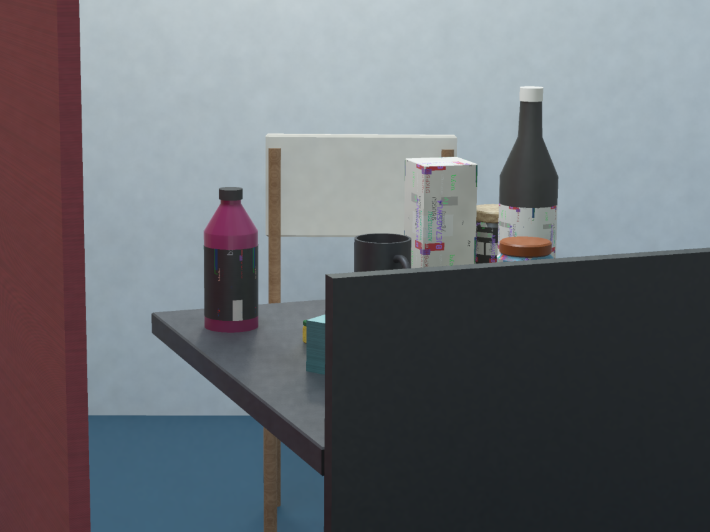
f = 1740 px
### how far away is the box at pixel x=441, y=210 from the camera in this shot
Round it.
The z-distance from the camera to the box at pixel x=441, y=210 is 2.3 m.

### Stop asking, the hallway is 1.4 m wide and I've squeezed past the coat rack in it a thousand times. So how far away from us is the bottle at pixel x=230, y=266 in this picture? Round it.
The distance between the lens and the bottle at pixel x=230, y=266 is 2.2 m.

